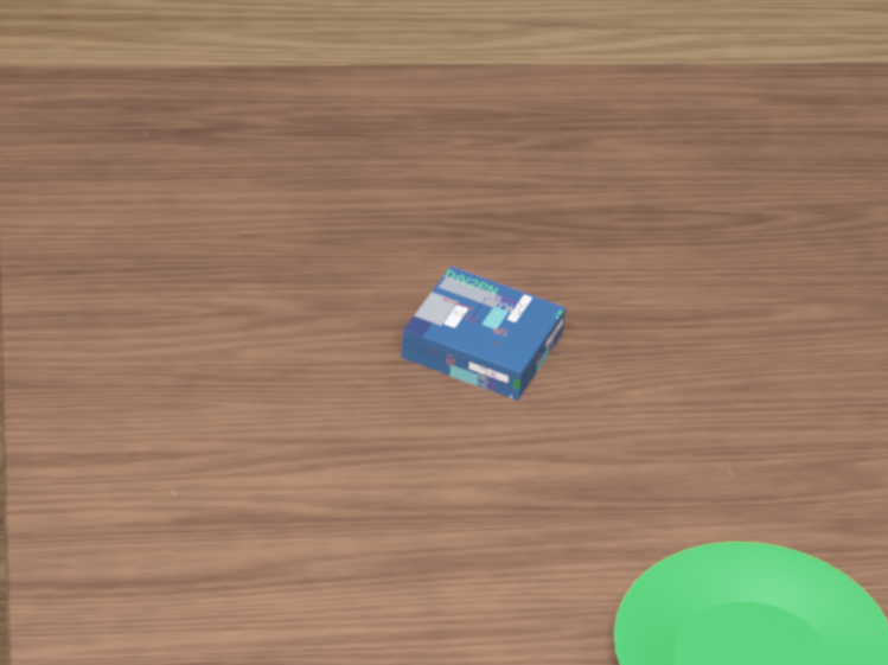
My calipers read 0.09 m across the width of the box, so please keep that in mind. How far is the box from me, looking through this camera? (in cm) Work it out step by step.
True span ≈ 9.0 cm (from the question)
Opposite edges: (419, 308), (546, 356)
Span in pixels = √((546 − 419)² + (356 − 308)²) = 136 px
Focal length ≈ 2910 px
Distance = focal length × true span ÷ span in pixels = 2910 × 9.0 ÷ 136 = 192.6 cm
